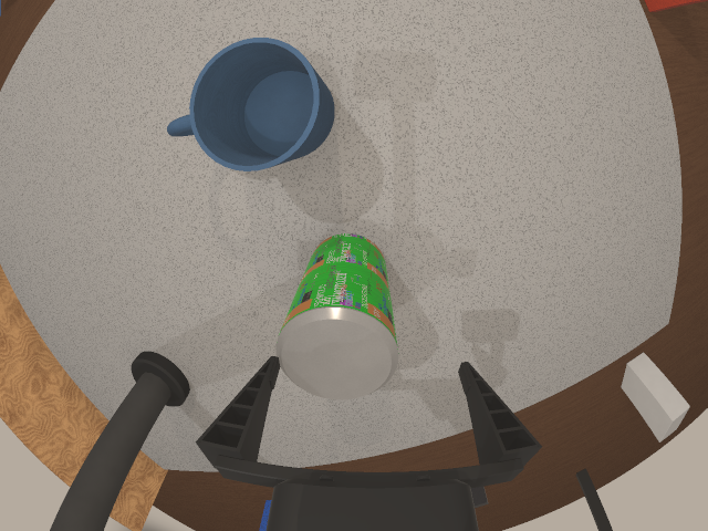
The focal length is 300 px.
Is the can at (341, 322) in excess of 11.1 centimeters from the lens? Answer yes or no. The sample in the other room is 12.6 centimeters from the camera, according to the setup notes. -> Yes.
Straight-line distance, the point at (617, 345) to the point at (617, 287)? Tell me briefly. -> I'd say 11.1 centimeters.
